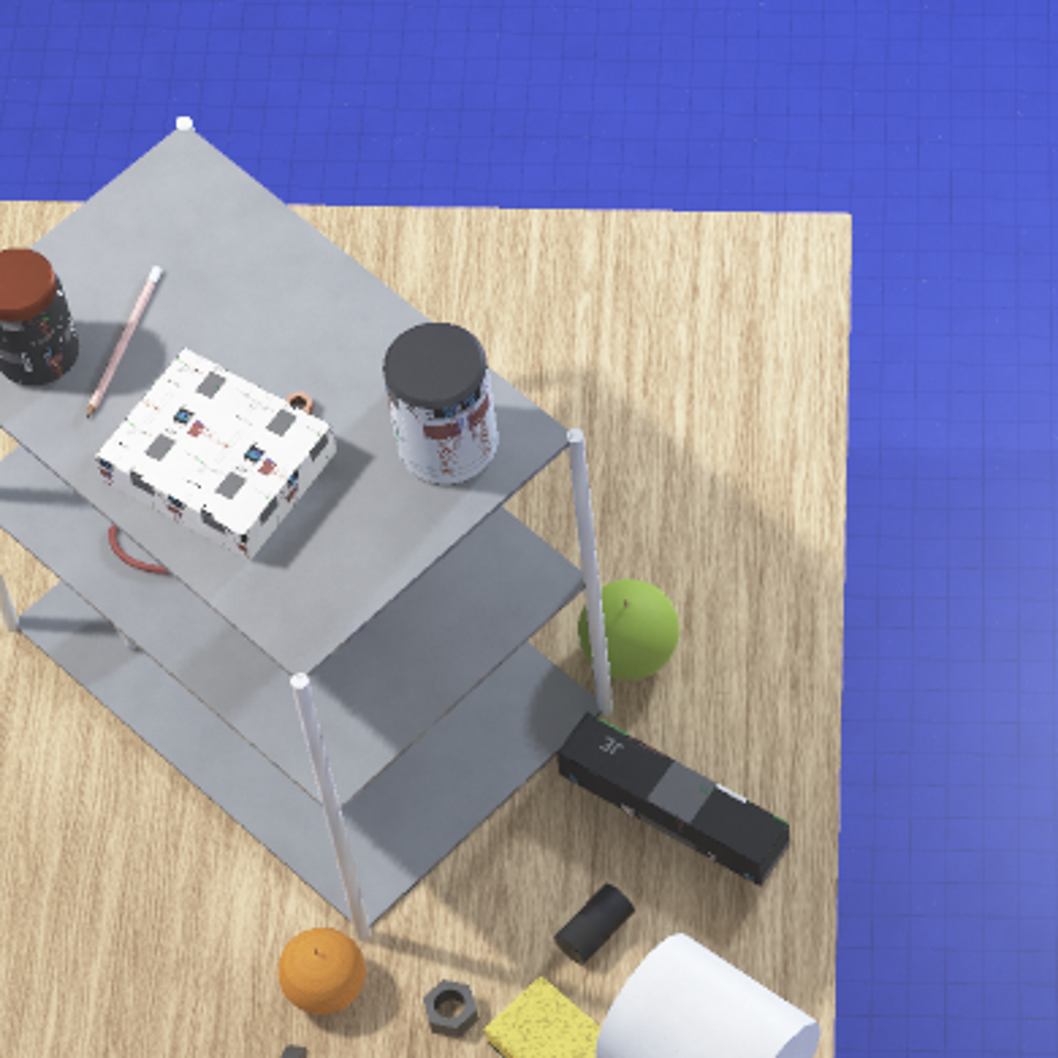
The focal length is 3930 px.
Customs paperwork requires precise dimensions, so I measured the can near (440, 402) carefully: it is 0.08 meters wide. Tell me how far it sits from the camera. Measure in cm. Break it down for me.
True span = 8.0 cm (as stated)
Edges: (392, 411), (489, 395)
Apparent span = sqrt((489 - 392)**2 + (411 - 395)**2) = 98 px
Depth = focal length * true span / apparent span = 3930 * 8.0 / 98 = 320.8 cm
